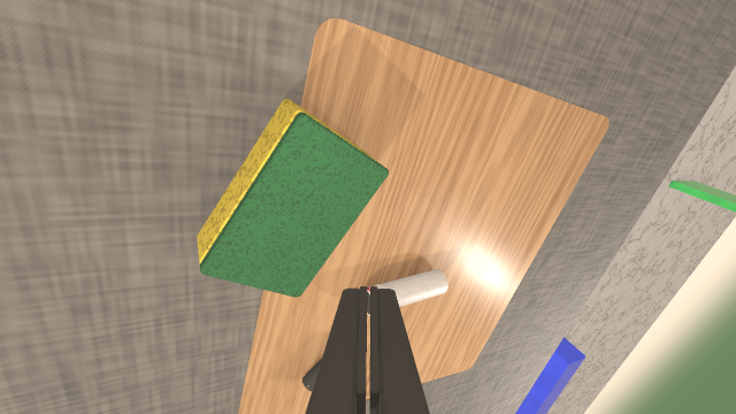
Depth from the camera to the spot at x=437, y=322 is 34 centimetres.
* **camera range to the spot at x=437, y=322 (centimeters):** 34
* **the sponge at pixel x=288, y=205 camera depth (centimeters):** 16.3
